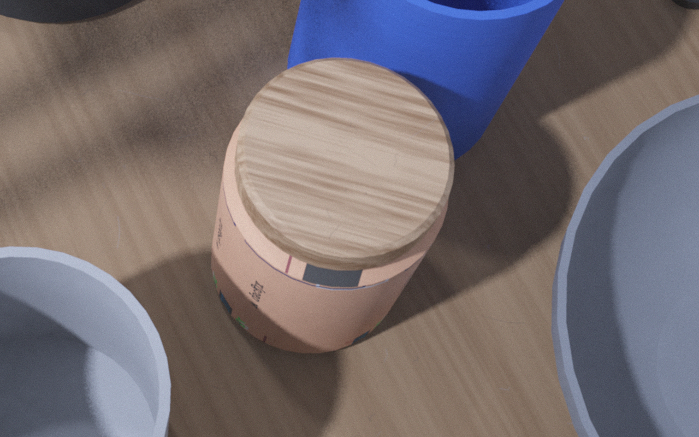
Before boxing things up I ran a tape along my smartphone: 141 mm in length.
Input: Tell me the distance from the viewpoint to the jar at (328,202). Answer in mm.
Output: I'd estimate 327 mm.
